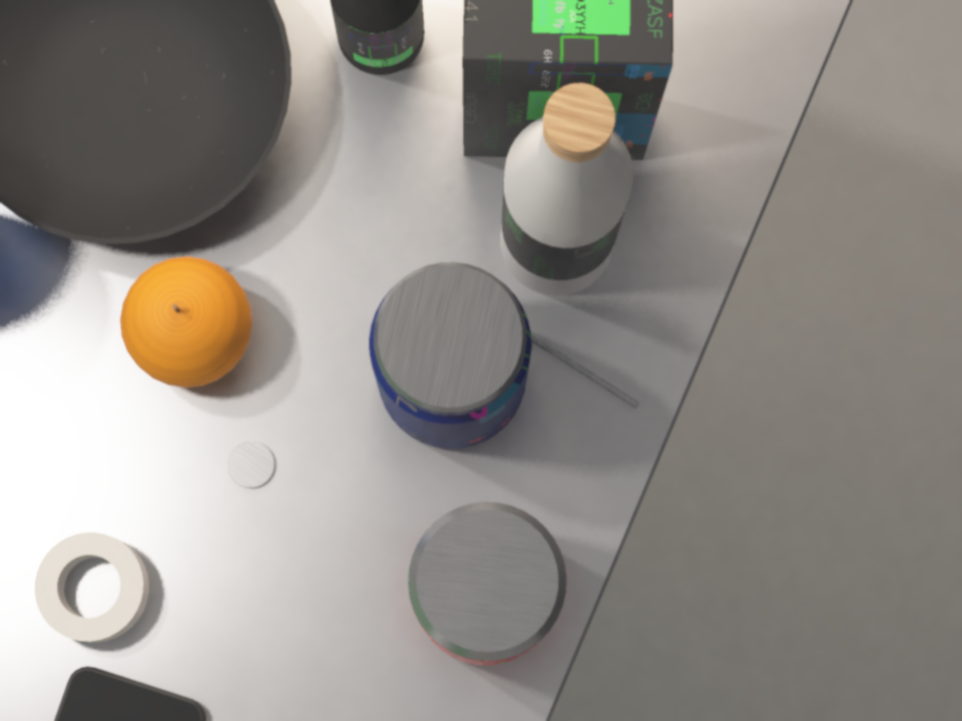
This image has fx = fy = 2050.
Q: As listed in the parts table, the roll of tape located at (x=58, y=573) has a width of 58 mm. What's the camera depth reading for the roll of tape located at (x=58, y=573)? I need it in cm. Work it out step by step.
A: True size ≈ 5.8 cm (given)
Opposite edges: (34, 586), (148, 586)
Apparent size = 148 − 34 = 114 px
Depth = focal length × true size ÷ apparent size = 2050 × 5.8 ÷ 114 = 104.3 cm
